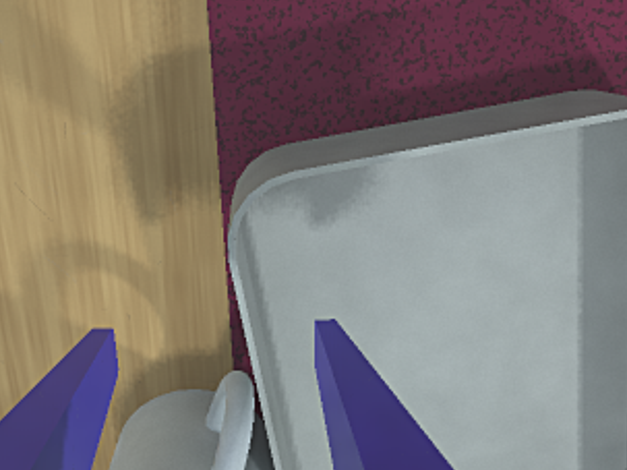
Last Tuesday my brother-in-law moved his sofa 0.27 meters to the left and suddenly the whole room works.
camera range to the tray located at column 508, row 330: 0.249 meters
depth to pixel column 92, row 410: 0.13 meters
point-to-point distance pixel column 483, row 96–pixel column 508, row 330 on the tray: 0.1 meters
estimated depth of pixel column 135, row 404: 0.248 meters
